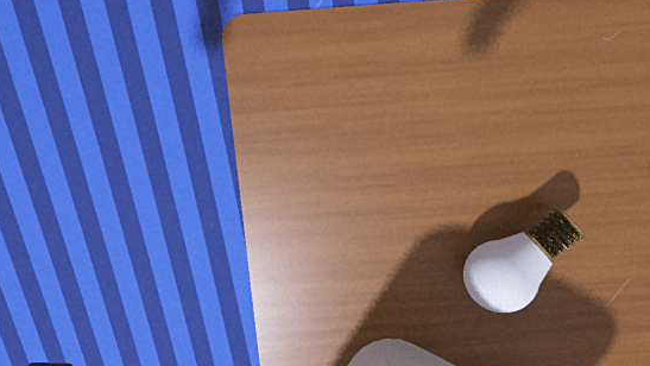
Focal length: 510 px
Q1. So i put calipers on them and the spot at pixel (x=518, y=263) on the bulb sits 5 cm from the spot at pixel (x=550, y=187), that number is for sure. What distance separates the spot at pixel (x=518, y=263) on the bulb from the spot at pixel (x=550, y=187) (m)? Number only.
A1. 0.05

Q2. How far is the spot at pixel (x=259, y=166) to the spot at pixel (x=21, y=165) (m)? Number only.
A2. 0.122

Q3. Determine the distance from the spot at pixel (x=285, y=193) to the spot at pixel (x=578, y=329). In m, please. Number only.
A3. 0.189

